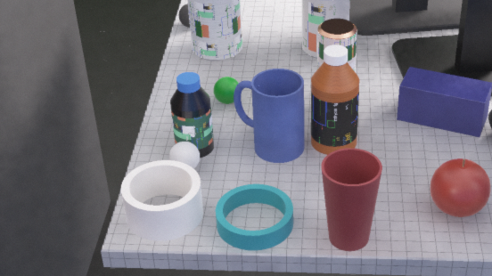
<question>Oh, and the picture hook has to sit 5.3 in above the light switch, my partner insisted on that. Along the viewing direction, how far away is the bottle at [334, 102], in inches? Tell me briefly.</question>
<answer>That's 43.2 in.</answer>
